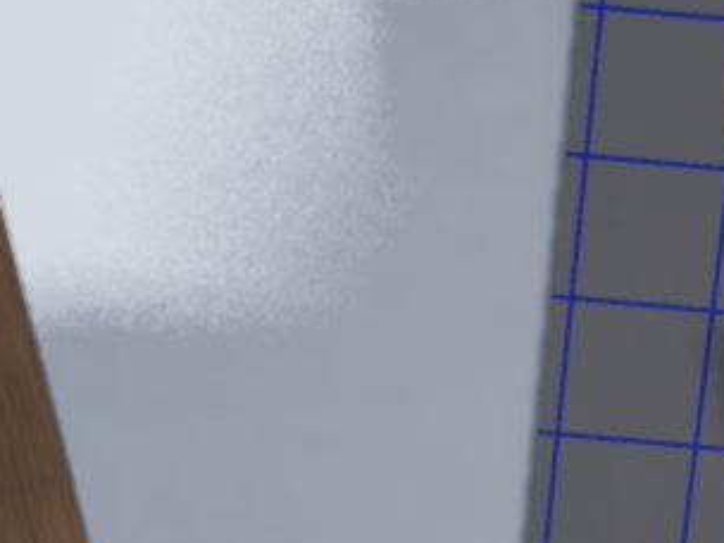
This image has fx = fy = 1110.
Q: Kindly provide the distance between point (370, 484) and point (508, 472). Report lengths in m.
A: around 0.03 m
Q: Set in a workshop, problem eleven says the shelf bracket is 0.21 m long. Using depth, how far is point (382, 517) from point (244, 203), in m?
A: around 0.08 m
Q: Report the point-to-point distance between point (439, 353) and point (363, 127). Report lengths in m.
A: around 0.06 m
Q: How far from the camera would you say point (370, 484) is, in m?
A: around 0.27 m
